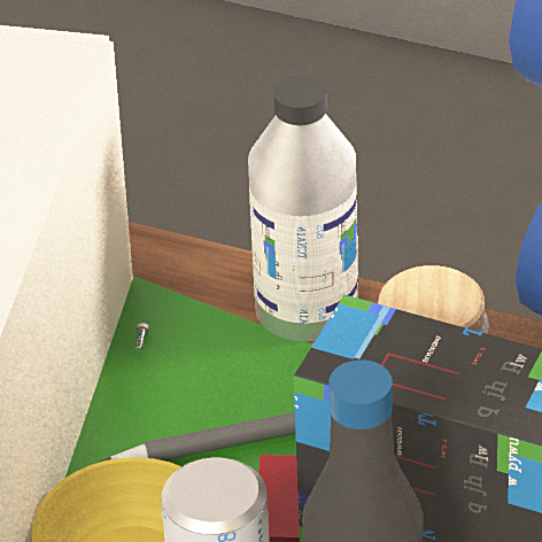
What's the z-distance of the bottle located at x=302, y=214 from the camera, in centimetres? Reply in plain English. Relative to the camera, the bottle located at x=302, y=214 sits at a depth of 169 centimetres.
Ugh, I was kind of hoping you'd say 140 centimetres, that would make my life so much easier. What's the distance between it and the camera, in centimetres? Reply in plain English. The depth of the bottle located at x=302, y=214 is 169 centimetres.
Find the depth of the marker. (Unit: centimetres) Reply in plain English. Seen from the camera, the marker lies at a depth of 169 centimetres.
